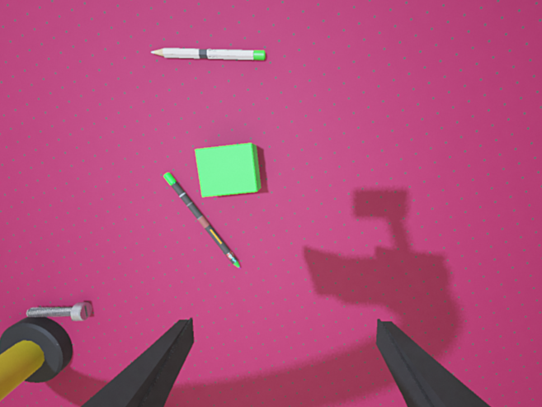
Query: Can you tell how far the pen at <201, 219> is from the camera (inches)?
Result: Roughly 12.6 in.
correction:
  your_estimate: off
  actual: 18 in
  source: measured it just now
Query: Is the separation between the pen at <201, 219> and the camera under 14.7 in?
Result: no
